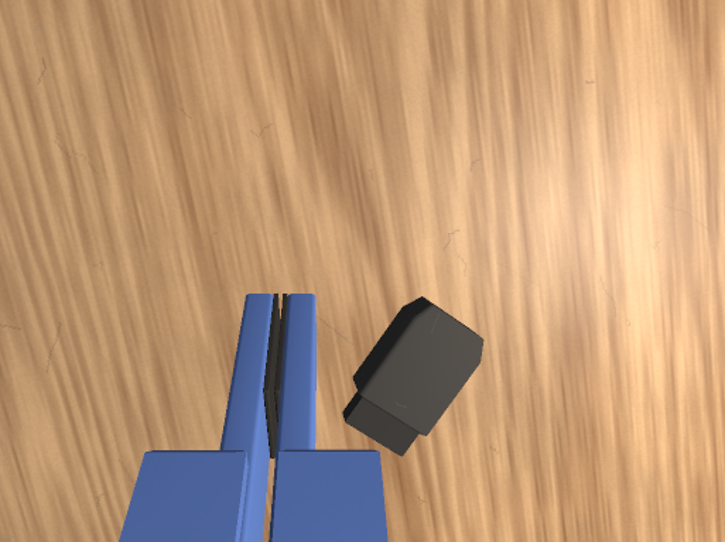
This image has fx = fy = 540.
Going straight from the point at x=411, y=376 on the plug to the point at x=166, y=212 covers 0.084 m.
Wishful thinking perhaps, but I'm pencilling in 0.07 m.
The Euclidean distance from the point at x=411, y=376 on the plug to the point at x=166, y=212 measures 0.084 m.
